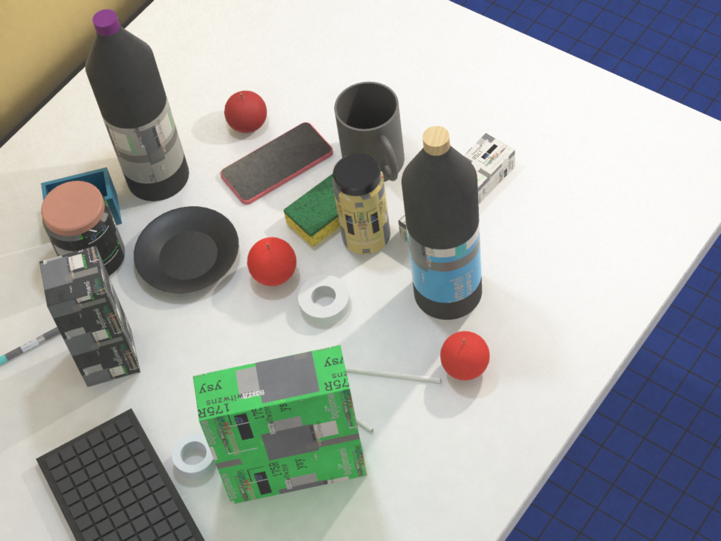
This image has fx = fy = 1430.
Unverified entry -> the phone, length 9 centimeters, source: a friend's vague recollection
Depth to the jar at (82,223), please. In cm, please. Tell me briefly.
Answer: In camera coordinates, the jar at (82,223) has a depth of 181 centimetres.
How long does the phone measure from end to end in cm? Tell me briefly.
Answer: The span of the phone along its longest direction is 15 centimetres.
